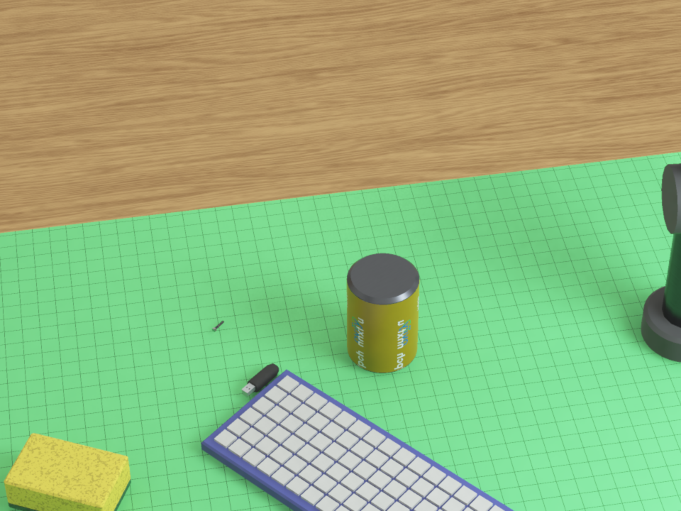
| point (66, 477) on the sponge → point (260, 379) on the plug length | 0.24 metres |
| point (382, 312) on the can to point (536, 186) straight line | 0.36 metres |
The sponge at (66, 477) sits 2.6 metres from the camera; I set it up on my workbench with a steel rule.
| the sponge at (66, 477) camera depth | 2.6 metres |
